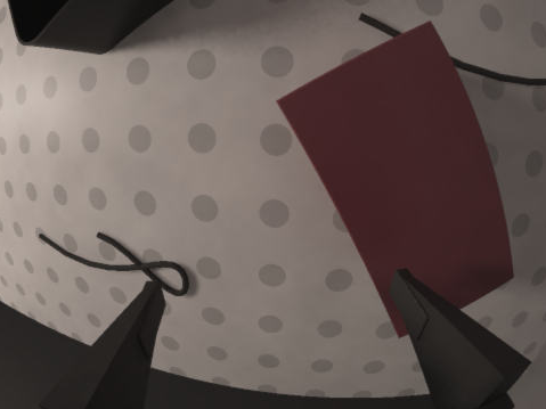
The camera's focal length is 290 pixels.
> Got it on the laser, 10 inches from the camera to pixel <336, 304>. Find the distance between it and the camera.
10 inches.
